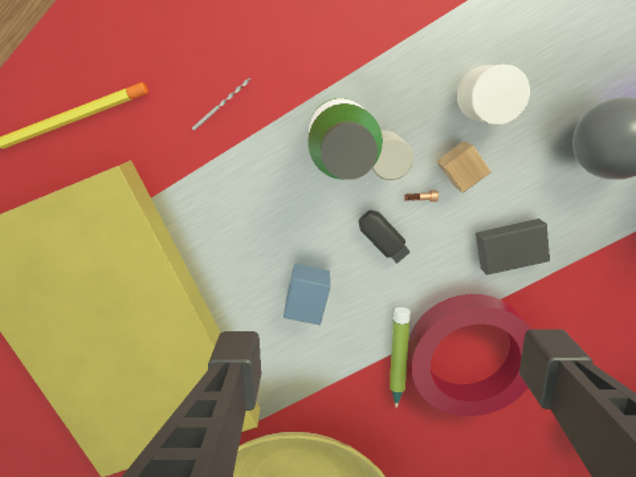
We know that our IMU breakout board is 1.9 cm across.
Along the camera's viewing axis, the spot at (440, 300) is 40.7 cm out.
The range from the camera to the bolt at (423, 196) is 37 cm.
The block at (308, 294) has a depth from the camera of 37 cm.
